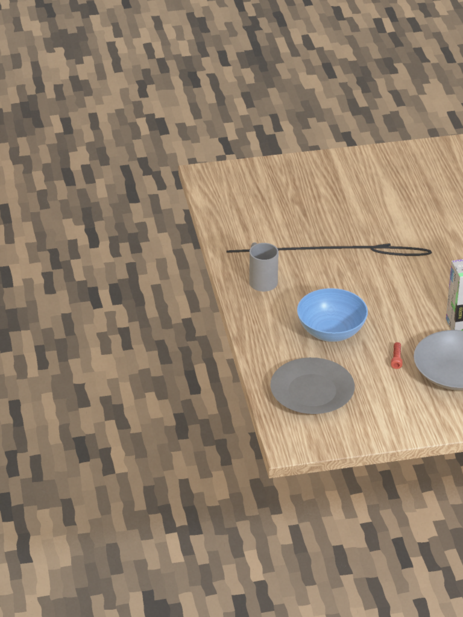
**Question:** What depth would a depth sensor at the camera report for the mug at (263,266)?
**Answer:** About 415 cm

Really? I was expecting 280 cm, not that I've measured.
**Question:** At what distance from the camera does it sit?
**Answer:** About 415 cm

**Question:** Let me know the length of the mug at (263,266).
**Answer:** About 11 cm

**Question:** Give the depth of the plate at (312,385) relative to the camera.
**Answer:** About 394 cm

